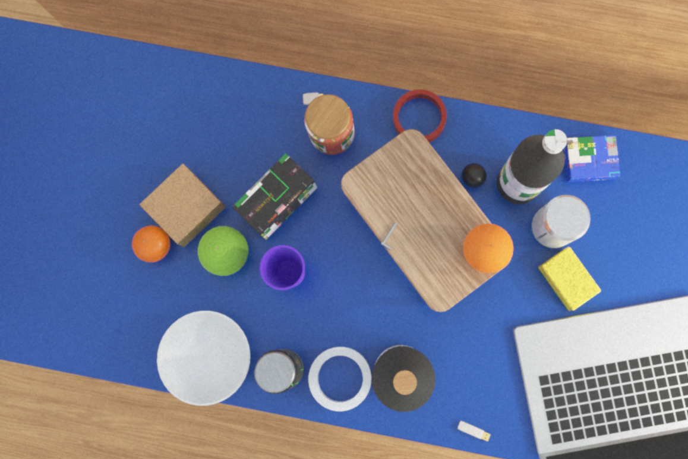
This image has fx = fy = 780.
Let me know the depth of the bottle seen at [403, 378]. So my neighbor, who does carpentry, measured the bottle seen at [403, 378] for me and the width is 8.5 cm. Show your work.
Actual span ≈ 8.5 cm (given)
Edges: (374, 369), (433, 389)
Apparent span = √((433 - 374)² + (389 - 369)²) = 62 px
Distance from the camera = focal length · actual span / apparent span = 780 · 8.5 / 62 = 106.9 cm
